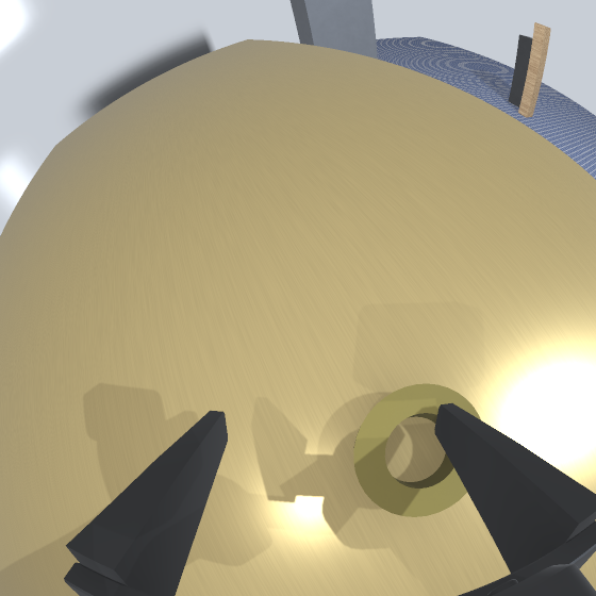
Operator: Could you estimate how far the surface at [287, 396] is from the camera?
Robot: 13.4cm.
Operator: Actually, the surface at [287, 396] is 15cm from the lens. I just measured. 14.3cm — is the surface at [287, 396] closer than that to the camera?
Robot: nope
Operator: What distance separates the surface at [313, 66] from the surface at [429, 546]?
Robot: I get 69.7cm.
